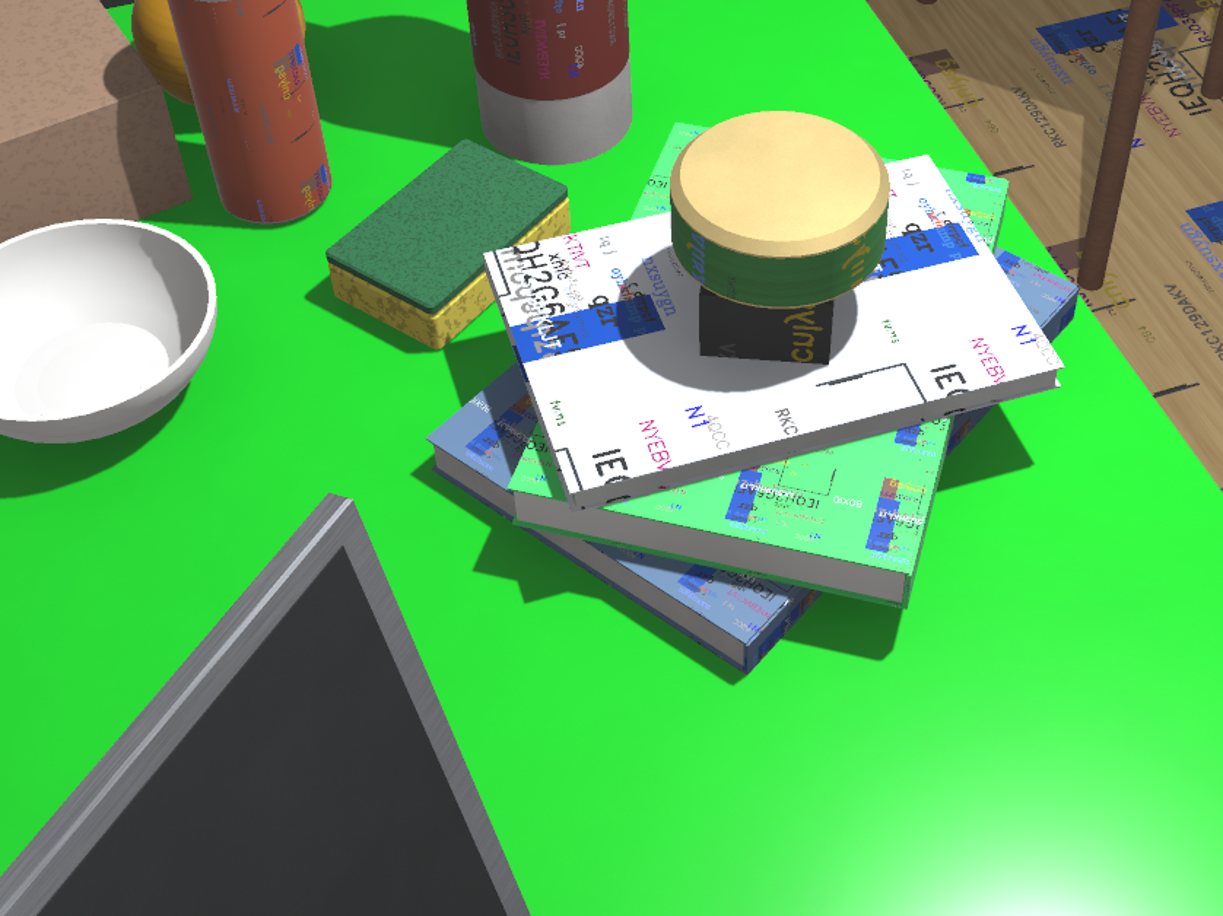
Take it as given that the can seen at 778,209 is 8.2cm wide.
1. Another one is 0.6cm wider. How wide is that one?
8.8cm.
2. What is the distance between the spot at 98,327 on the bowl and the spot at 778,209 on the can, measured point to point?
32.4cm.
